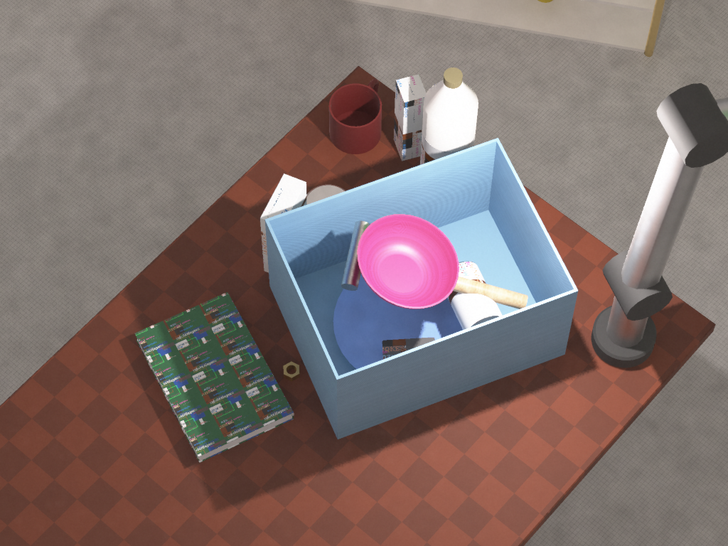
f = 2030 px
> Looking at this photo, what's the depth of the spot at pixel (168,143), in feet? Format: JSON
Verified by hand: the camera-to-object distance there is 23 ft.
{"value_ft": 23}
